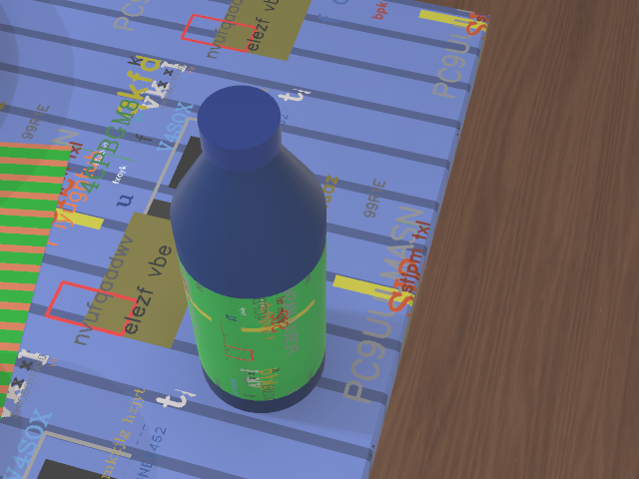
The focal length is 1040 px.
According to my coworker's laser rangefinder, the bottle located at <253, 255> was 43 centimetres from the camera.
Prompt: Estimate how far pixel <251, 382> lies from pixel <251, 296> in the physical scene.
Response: roughly 8.5 centimetres

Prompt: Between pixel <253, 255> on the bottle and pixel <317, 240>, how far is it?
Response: roughly 3.1 centimetres

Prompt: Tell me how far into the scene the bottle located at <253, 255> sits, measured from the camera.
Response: 43 centimetres

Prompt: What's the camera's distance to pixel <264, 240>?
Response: roughly 42.8 centimetres

